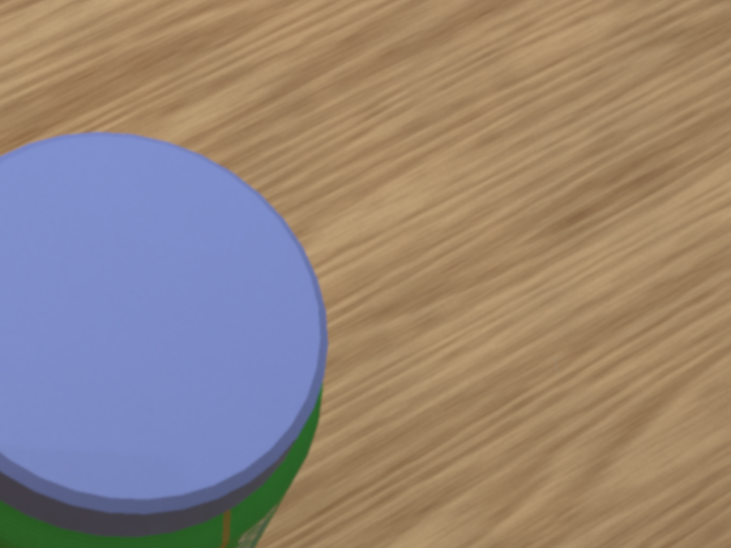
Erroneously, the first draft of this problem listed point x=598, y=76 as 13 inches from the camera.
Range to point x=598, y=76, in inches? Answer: 28.9 inches
